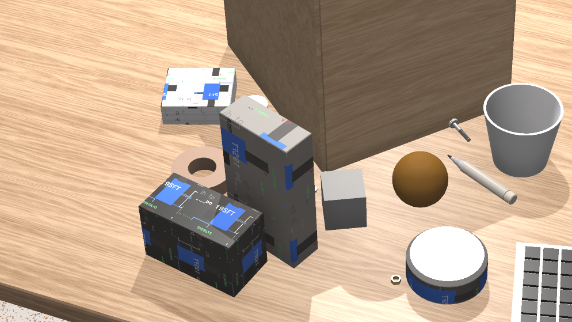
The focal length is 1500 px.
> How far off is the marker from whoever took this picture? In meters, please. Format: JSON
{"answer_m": 1.66}
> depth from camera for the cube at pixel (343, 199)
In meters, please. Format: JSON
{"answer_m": 1.6}
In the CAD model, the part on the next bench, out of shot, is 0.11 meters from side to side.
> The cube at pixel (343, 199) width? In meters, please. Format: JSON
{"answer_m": 0.05}
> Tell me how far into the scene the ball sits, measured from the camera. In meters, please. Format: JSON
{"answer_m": 1.61}
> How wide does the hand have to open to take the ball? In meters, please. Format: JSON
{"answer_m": 0.06}
